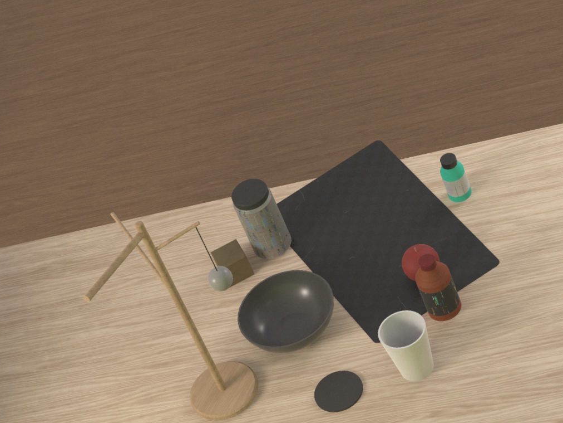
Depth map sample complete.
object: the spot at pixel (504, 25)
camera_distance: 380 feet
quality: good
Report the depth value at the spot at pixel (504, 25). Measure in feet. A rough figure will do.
I think there's been a mix-up: it looks like 18 feet, not 380 feet.

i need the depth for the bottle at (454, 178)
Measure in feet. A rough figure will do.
13 feet.

